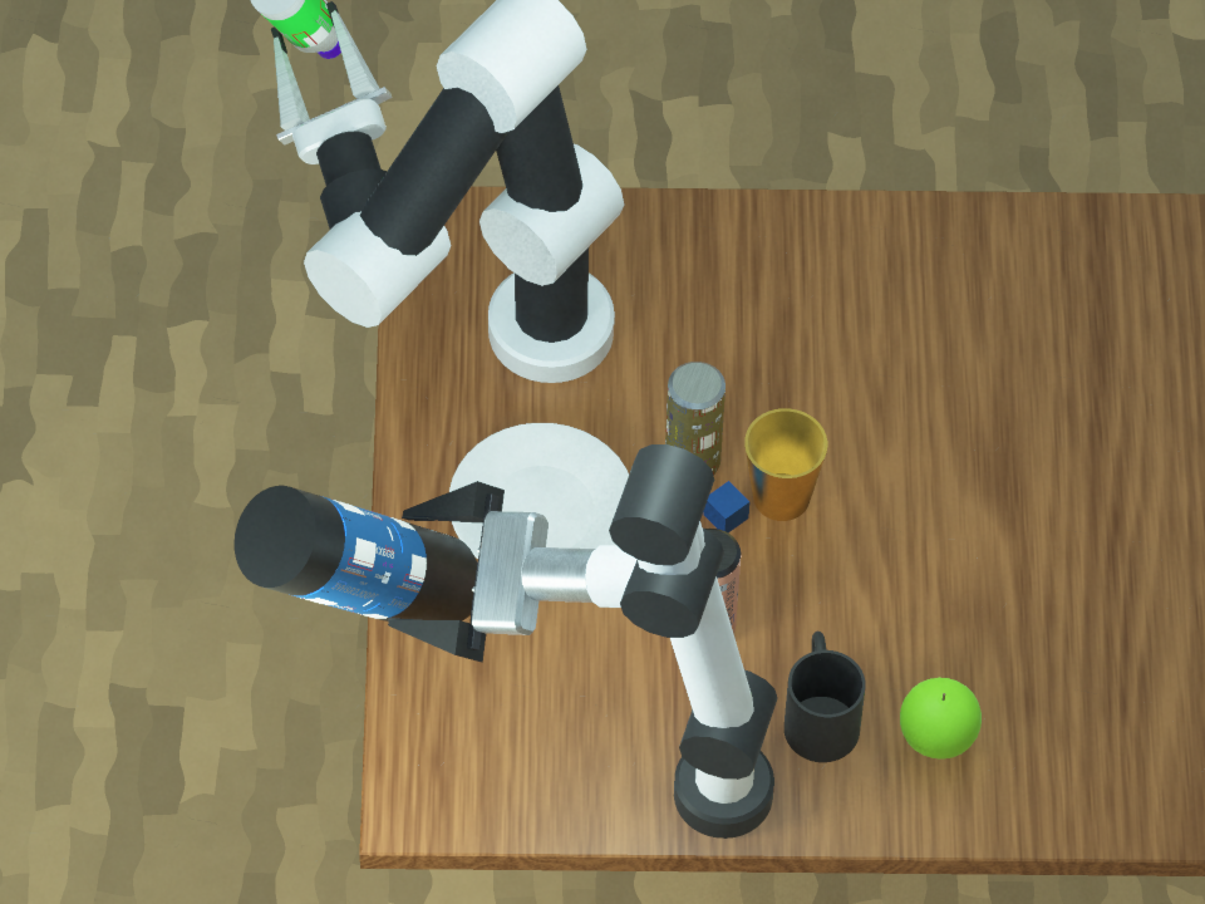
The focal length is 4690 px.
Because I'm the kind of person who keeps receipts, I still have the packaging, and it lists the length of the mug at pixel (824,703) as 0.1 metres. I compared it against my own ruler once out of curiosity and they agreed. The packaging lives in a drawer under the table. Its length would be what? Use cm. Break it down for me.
Actual span: about 10.0 cm, as given
Answer: 10.0 cm
